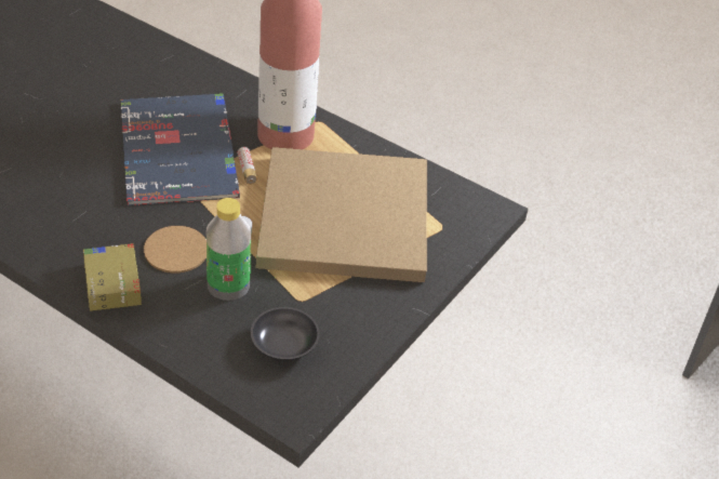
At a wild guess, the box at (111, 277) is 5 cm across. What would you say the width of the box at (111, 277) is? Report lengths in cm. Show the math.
Depth ≈ 162.3 cm
Endpoints: (87, 280), (137, 274)
Size in the image = √((137 - 87)² + (280 - 274)²) = 50 px
Focal length ≈ 1220 px
Actual size = depth × size in the image / focal length = 162.3 × 50 / 1220 = 6.7 cm
